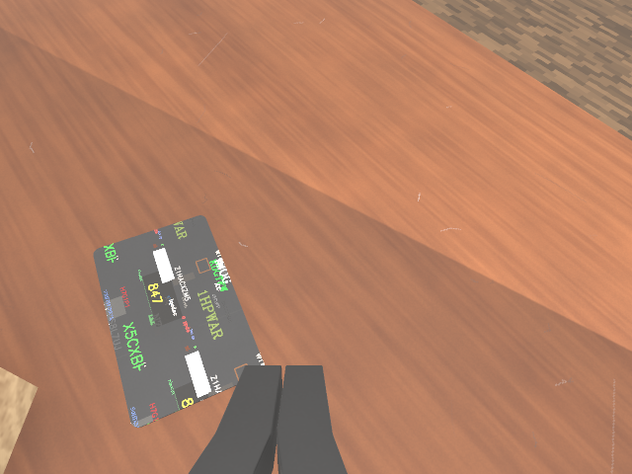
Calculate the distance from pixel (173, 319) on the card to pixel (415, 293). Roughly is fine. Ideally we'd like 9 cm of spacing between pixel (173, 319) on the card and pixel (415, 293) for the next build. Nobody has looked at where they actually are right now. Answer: Measured point to point, pixel (173, 319) on the card and pixel (415, 293) are 11 cm apart.
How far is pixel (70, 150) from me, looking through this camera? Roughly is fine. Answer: Pixel (70, 150) has a depth from the camera of 24 cm.
